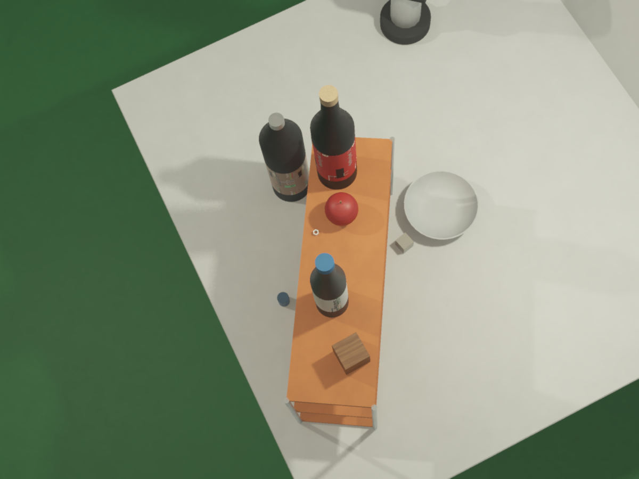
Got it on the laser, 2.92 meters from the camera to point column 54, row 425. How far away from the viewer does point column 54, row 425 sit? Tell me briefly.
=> The scene depth at point column 54, row 425 is 2.92 meters.
